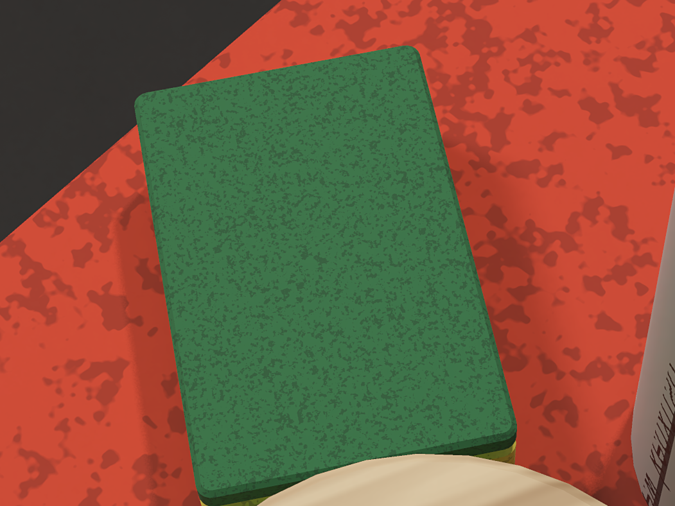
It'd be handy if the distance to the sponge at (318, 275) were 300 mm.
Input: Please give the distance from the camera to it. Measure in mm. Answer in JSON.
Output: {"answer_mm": 349}
